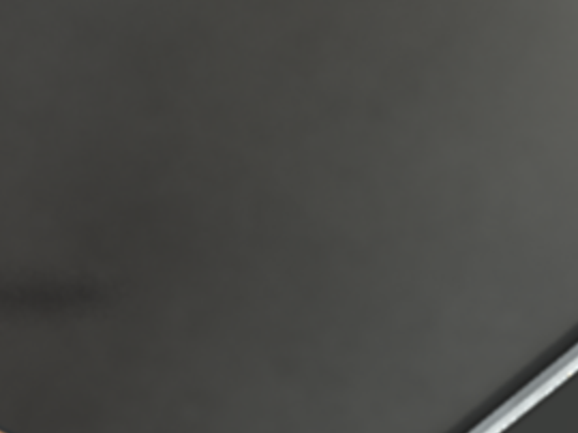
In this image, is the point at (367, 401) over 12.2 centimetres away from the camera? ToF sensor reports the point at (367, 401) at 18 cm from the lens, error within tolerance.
Yep.
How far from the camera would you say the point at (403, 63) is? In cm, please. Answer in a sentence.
The depth is 15 centimetres.
